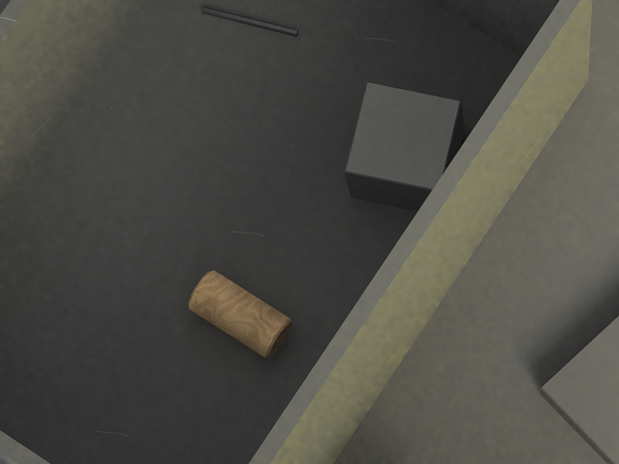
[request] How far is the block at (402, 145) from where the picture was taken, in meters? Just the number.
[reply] 1.5
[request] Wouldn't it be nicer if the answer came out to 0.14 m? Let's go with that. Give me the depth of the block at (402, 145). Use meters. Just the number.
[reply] 1.5
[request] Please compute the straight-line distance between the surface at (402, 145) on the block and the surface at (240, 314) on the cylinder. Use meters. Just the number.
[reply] 0.13
